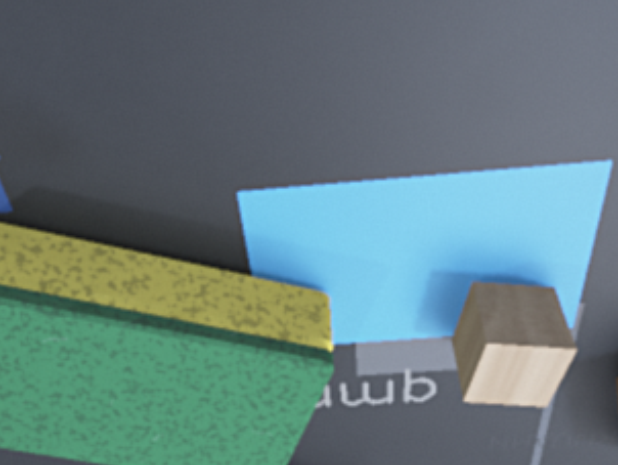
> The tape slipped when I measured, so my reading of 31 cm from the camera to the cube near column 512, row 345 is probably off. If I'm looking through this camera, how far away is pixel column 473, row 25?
Maybe 15.4 cm.
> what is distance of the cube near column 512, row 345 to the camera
About 17.8 cm from the camera.
